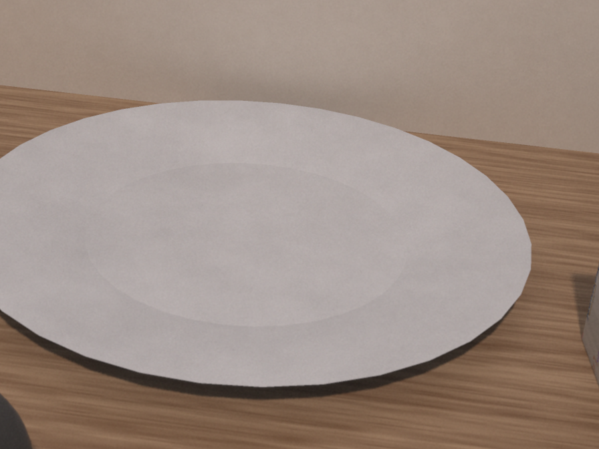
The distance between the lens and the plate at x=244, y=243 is 51.8 cm.
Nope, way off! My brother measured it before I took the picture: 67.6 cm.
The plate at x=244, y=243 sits 67.6 cm from the camera.
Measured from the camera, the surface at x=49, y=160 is 72.7 cm away.
